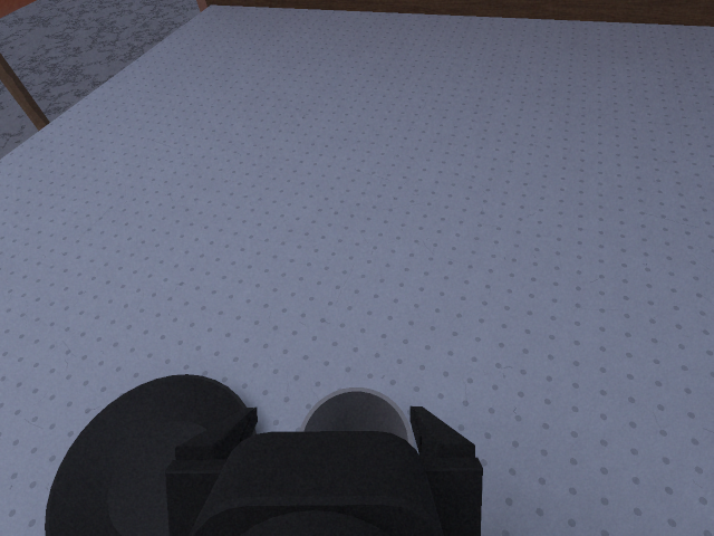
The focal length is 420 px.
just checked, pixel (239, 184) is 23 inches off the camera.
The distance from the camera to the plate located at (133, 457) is 14 inches.
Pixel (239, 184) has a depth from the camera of 23 inches.
